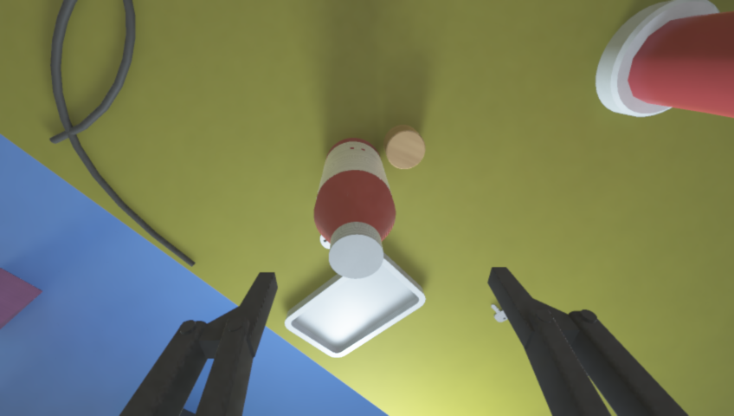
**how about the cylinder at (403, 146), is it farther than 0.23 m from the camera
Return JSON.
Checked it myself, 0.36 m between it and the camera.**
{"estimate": true}

